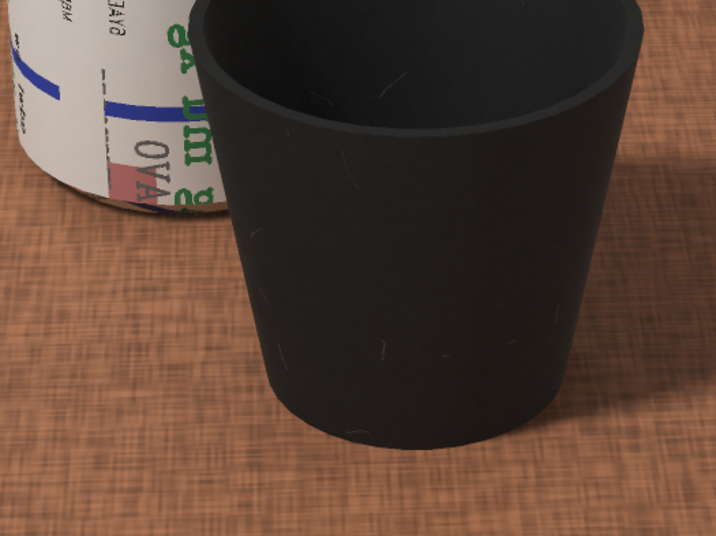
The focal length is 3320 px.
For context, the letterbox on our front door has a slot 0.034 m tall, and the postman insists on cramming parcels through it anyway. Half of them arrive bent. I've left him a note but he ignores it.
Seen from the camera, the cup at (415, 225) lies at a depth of 0.641 m.
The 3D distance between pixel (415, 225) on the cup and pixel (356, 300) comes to 0.024 m.
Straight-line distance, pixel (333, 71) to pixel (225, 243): 0.06 m.
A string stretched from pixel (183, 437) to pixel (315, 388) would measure 0.03 m.
